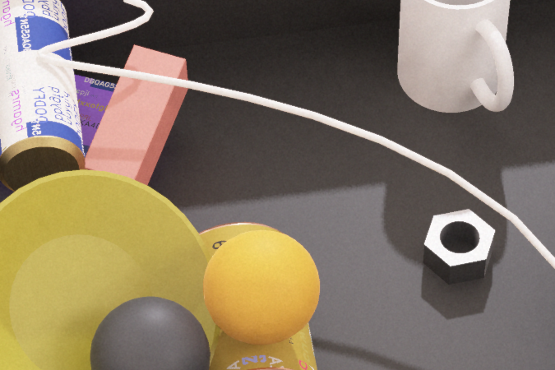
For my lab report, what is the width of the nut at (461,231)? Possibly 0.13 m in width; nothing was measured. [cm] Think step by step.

Depth ≈ 145.6 cm
Edges: (427, 236), (490, 257)
Size in pixels = √((490 − 427)² + (257 − 236)²) = 66 px
Focal length ≈ 2400 px
True size = depth × size in pixels ÷ focal length = 145.6 × 66 ÷ 2400 = 4.0 cm
